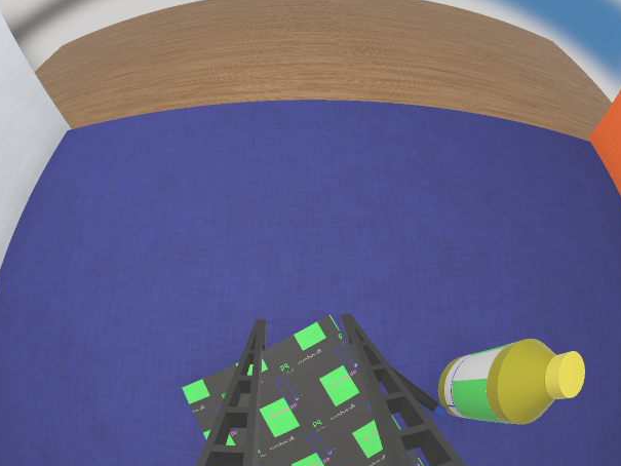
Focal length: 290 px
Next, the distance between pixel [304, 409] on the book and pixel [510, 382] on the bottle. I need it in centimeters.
17.2 centimetres
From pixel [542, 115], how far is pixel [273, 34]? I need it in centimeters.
248.8 centimetres
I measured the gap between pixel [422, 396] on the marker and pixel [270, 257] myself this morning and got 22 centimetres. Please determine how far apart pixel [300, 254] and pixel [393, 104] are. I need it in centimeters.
32.4 centimetres
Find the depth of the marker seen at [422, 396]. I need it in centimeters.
23.6 centimetres
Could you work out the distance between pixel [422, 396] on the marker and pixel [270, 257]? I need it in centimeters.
22 centimetres
